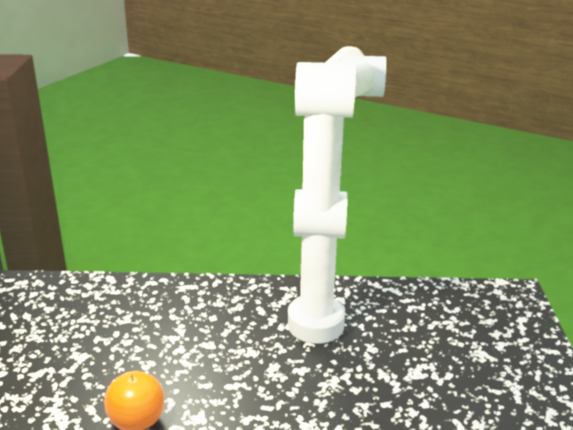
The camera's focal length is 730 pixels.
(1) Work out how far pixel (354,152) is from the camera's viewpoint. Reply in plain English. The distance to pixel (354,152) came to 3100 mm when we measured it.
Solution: Using the given value, 3100 mm.
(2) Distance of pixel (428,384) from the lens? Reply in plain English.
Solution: 869 mm from the camera.
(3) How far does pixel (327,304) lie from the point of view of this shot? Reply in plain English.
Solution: 922 mm.
